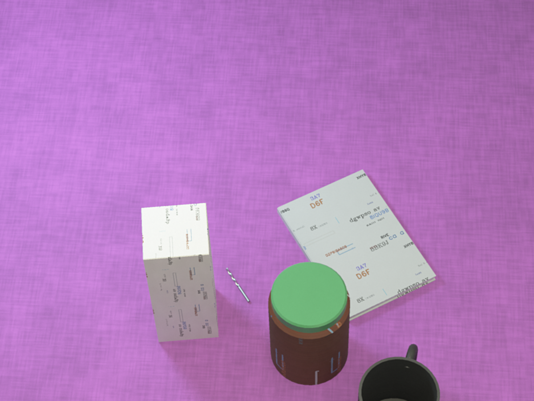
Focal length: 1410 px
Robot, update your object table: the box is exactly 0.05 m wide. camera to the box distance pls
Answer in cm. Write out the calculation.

Physical size ~ 5.0 cm, as given
Opposite edges: (146, 276), (212, 269)
Size in pixels = sqrt((212 - 146)**2 + (276 - 269)**2) = 66 px
Depth = focal length * physical size / size in pixels = 1410 * 5.0 / 66 = 106.8 cm
